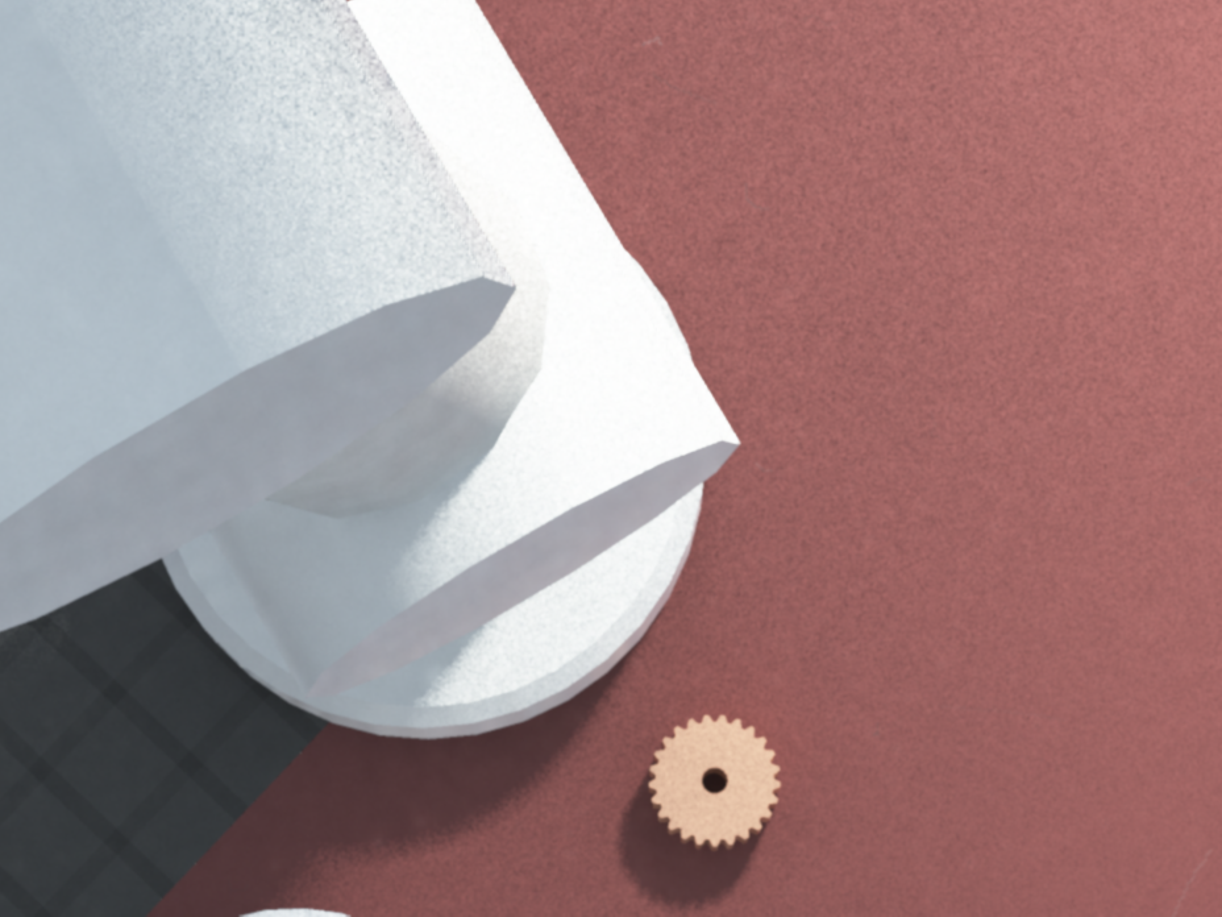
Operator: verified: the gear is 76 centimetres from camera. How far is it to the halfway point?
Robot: It works out to 38 centimetres.
